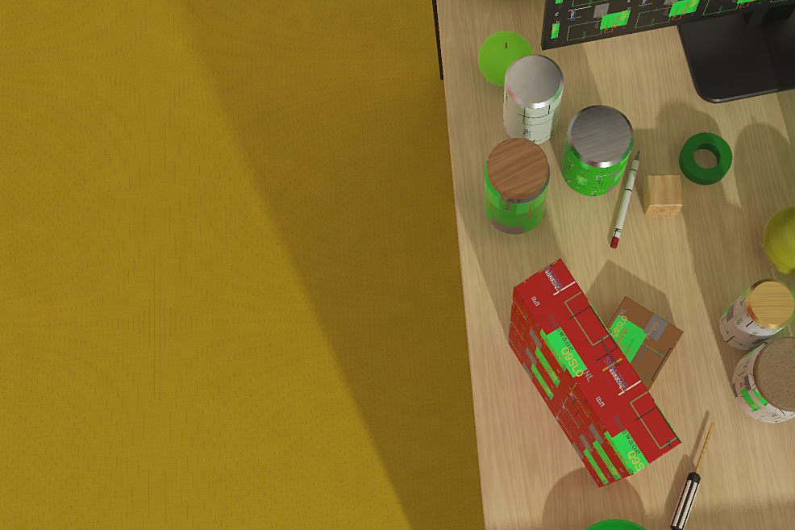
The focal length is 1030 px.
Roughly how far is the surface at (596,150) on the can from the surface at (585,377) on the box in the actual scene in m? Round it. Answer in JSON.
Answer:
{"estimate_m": 0.33}
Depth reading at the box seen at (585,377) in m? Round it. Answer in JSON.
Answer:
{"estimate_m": 0.88}
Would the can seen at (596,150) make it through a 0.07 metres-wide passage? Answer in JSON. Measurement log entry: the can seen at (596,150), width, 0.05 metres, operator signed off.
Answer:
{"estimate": true}
